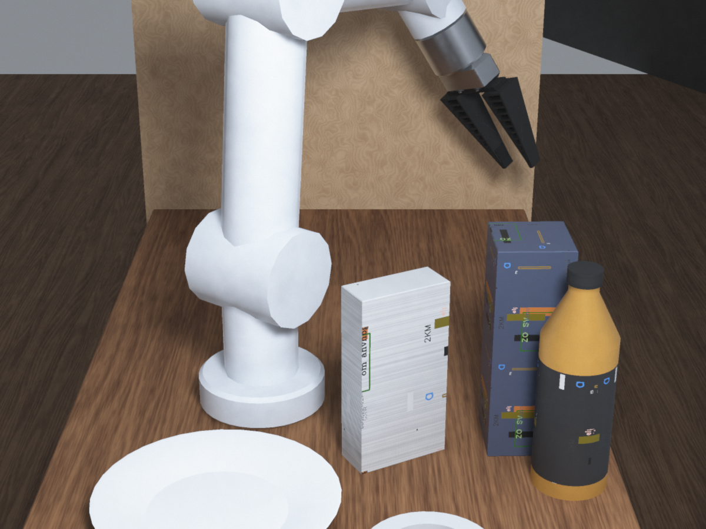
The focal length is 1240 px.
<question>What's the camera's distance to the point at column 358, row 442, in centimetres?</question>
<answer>~111 cm</answer>
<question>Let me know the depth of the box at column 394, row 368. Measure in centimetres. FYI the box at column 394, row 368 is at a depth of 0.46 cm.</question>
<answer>About 109.2 cm, going by the photo. Is 0.46 cm a typo?</answer>
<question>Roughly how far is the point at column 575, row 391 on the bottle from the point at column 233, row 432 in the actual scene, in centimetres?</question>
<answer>~32 cm</answer>
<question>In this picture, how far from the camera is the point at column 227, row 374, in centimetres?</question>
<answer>~121.3 cm</answer>
